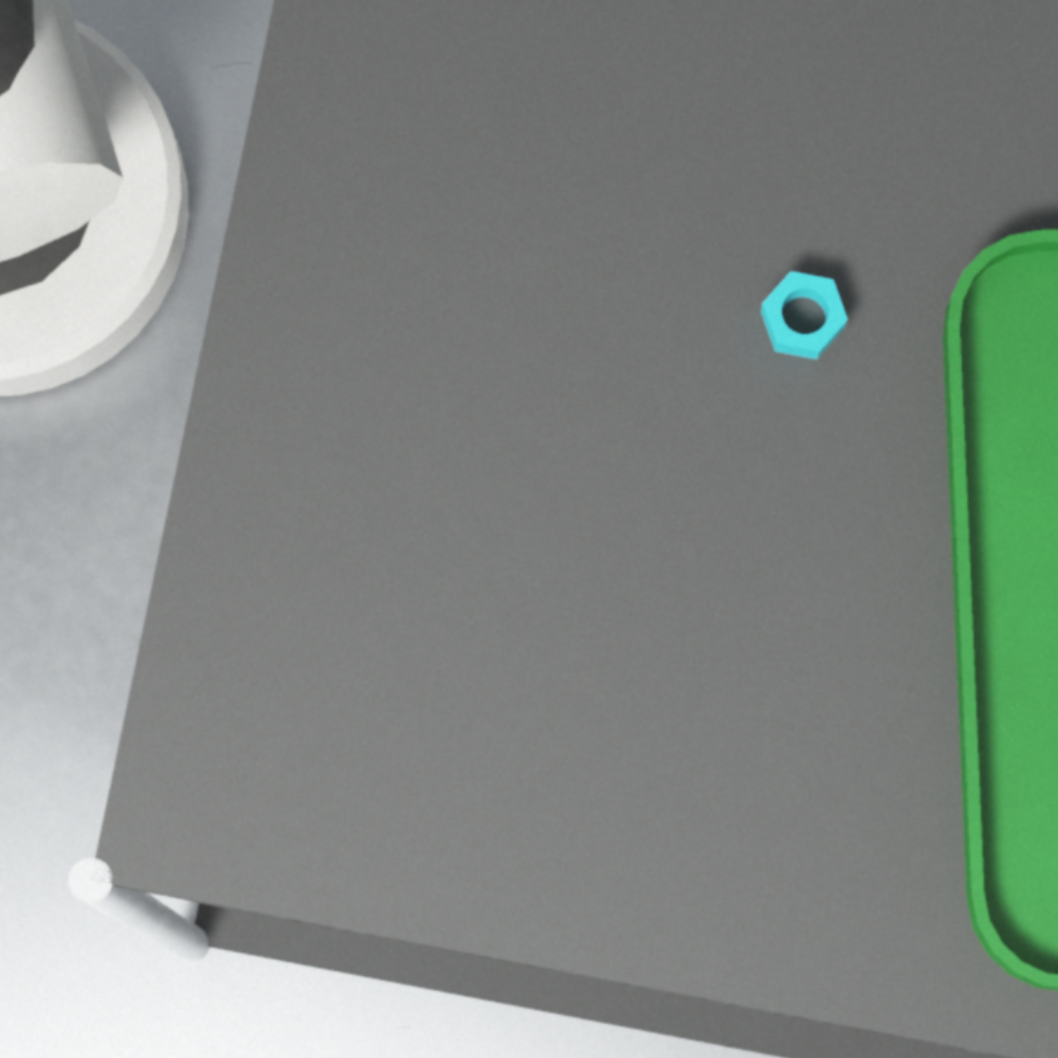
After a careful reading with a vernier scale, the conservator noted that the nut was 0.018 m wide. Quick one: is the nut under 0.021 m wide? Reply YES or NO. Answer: YES
